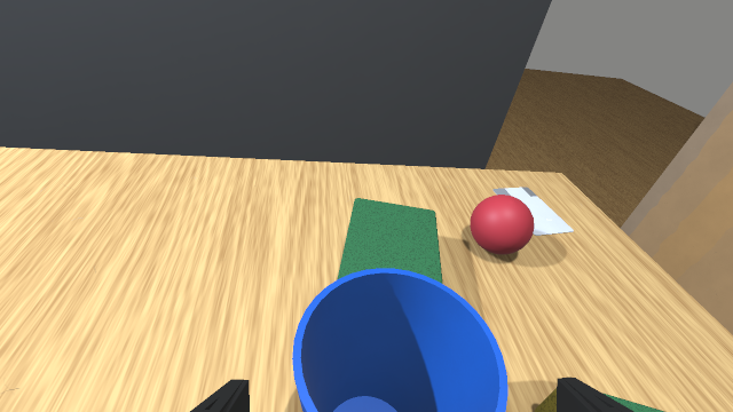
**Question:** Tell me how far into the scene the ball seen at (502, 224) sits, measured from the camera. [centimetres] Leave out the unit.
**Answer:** 30

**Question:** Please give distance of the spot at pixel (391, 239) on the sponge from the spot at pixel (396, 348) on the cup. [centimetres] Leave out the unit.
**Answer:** 10.1

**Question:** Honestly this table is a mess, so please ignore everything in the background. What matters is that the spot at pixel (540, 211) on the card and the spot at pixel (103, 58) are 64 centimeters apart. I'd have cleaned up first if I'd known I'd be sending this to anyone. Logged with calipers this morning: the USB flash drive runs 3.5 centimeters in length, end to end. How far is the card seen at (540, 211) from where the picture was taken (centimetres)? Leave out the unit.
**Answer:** 40.4

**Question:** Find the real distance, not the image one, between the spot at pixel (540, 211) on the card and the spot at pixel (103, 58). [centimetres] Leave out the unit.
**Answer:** 64

